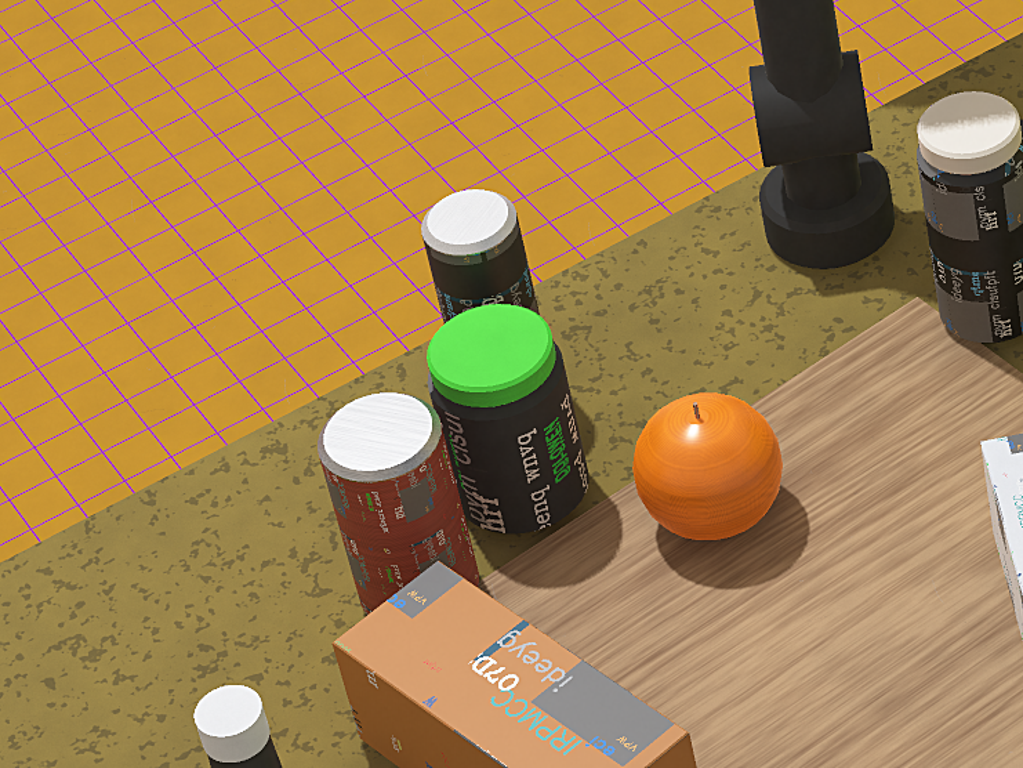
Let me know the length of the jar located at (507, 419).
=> Roughly 13 cm.
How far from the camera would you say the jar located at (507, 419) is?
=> Roughly 229 cm.
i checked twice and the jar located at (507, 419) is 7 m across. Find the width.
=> That 7 m doesn't fit this picture. I'd estimate 7 cm.
